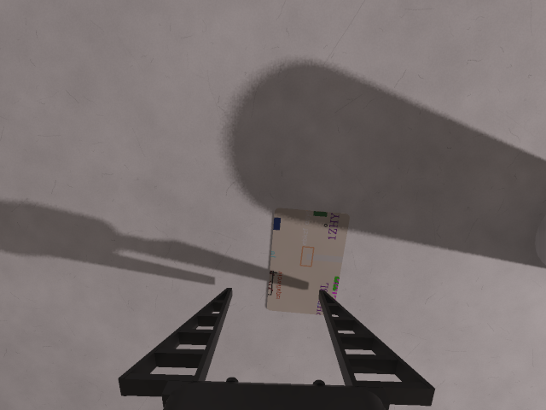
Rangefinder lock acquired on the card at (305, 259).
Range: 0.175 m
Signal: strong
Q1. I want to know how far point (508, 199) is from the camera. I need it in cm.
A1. 15.8

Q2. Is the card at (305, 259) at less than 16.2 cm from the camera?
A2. no

